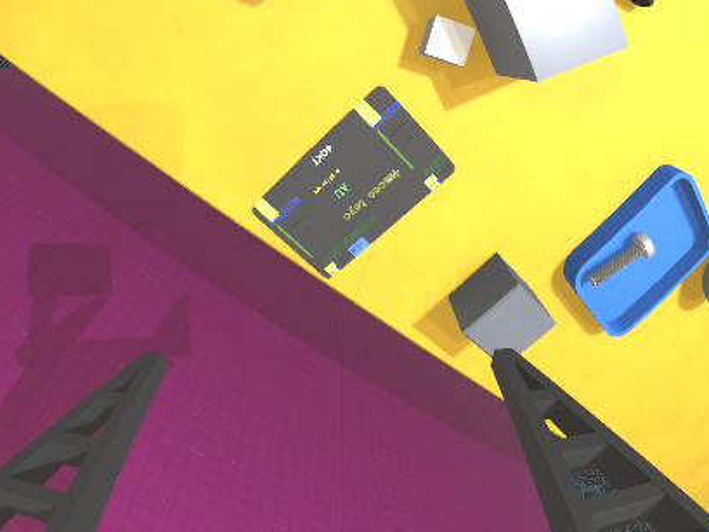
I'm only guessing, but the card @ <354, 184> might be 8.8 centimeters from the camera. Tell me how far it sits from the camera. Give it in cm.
about 19.9 centimeters
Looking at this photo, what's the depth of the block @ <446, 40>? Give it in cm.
about 15.5 centimeters
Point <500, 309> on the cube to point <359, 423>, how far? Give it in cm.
about 46.7 centimeters
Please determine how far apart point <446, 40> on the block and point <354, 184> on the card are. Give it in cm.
about 7.8 centimeters
